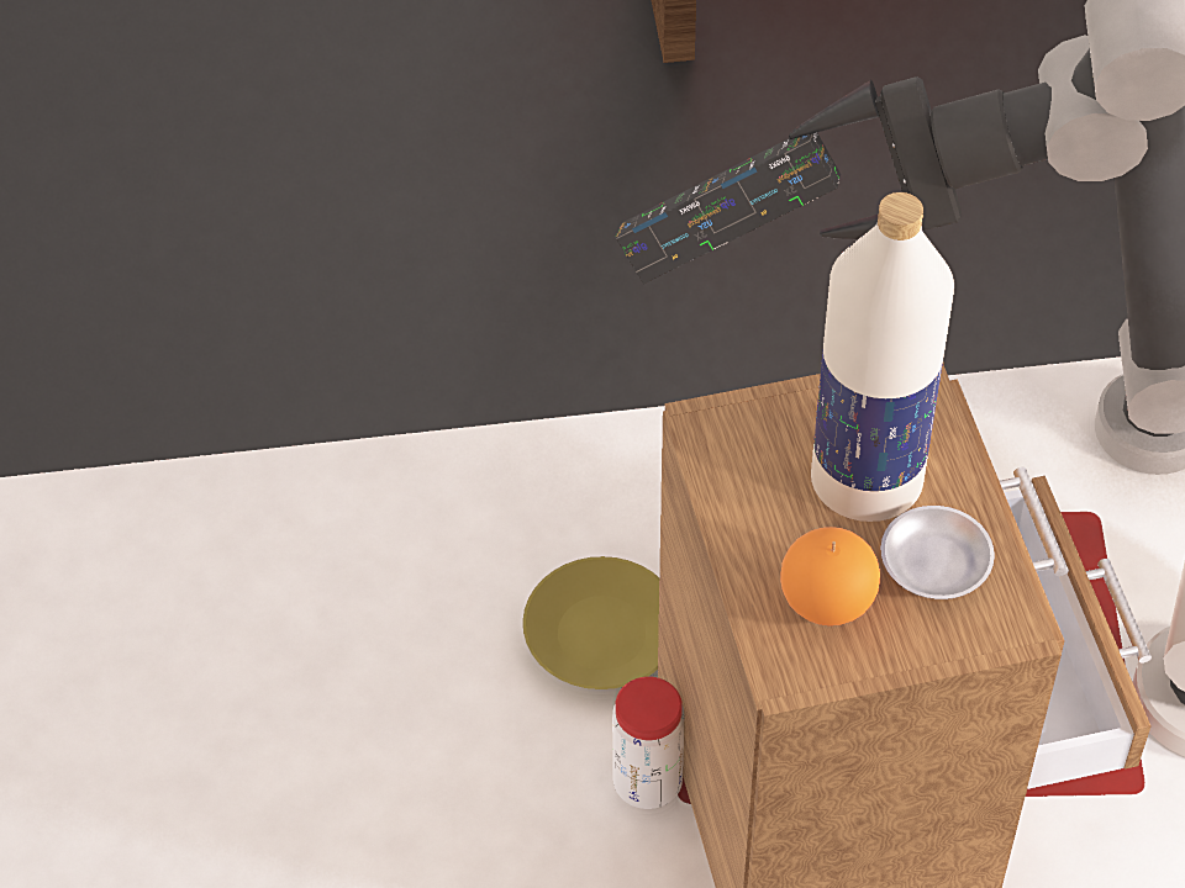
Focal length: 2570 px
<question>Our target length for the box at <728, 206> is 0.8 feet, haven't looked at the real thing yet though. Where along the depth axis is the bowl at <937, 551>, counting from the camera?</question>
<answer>The bowl at <937, 551> sits about 6.4 feet away.</answer>
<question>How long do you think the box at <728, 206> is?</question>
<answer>close to 0.7 feet</answer>
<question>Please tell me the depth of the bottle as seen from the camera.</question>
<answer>Depth: 6 feet.</answer>
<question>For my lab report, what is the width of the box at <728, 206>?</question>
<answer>My estimate is 0.2 feet.</answer>
